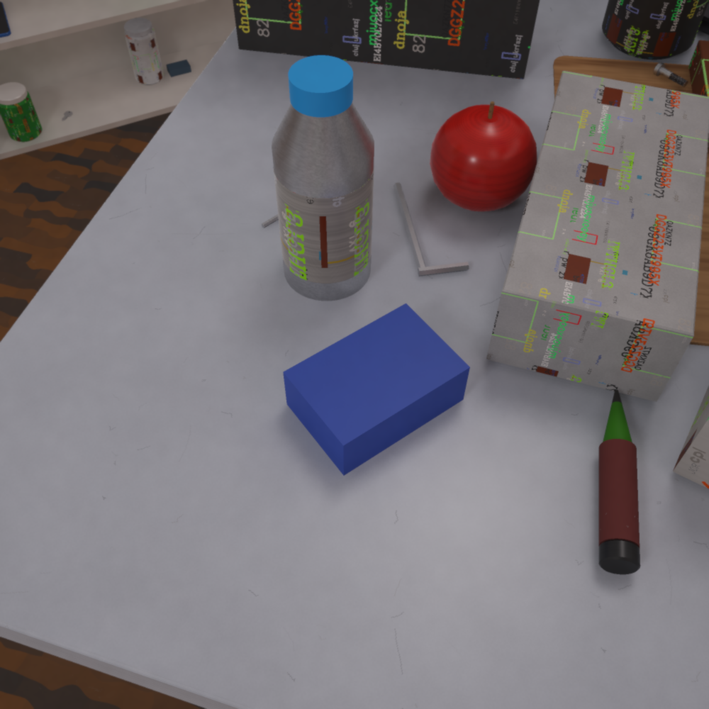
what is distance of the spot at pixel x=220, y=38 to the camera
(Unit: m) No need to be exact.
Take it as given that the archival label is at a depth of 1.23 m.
2.17
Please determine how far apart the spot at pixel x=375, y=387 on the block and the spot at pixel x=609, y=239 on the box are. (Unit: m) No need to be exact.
0.14
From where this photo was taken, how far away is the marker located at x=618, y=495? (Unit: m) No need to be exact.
0.36
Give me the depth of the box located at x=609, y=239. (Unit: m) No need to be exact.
0.4
